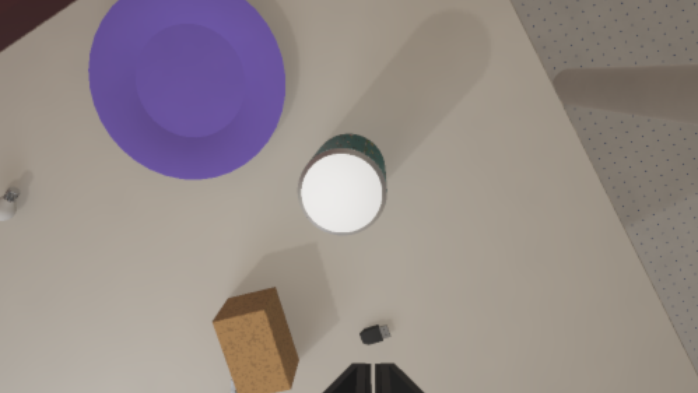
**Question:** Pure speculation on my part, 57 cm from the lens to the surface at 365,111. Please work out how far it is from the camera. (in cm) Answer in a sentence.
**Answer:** The depth of the surface at 365,111 is 49.7 cm.

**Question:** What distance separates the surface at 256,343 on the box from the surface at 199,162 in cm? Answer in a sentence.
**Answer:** The vector from the surface at 256,343 on the box to the surface at 199,162 has a length of 19.1 cm.

